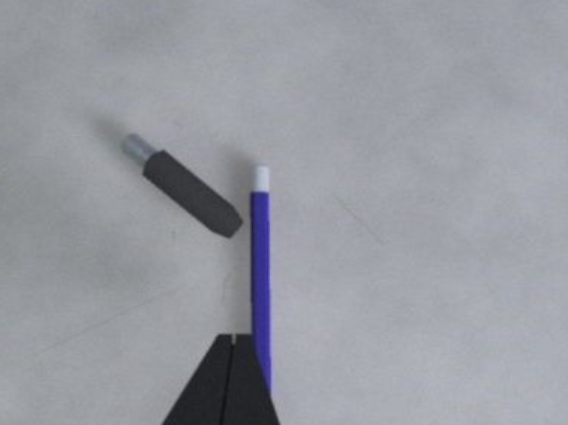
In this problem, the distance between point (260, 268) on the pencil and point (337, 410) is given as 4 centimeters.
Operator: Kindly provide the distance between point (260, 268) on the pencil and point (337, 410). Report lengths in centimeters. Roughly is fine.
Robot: It comes to 4 centimeters.
